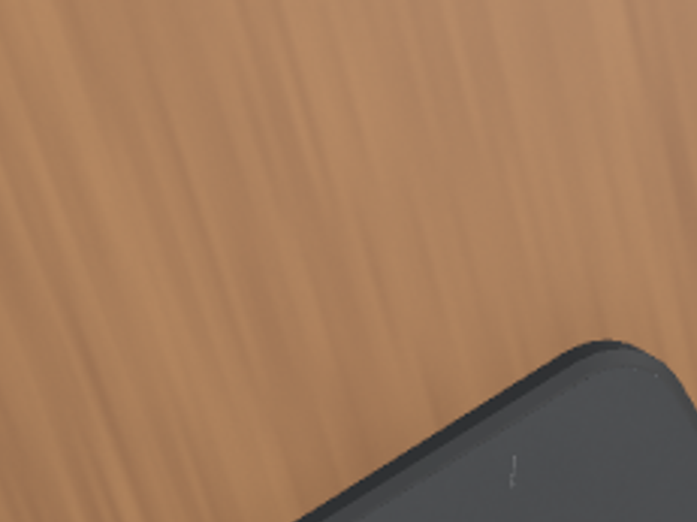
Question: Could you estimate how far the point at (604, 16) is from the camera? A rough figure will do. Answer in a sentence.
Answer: The point at (604, 16) sits 14 cm from the camera.

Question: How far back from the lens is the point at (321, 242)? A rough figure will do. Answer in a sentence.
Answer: The point at (321, 242) sits 14 cm from the camera.

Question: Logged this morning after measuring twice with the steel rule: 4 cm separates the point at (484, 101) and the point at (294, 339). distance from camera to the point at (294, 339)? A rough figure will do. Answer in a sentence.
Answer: The distance between the lens and the point at (294, 339) is 14 cm.

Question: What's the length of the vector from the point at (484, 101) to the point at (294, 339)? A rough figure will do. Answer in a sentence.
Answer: A string stretched from the point at (484, 101) to the point at (294, 339) would measure 4 cm.

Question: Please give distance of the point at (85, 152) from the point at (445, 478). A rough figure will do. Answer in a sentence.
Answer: The 3D distance between the point at (85, 152) and the point at (445, 478) comes to 6 cm.

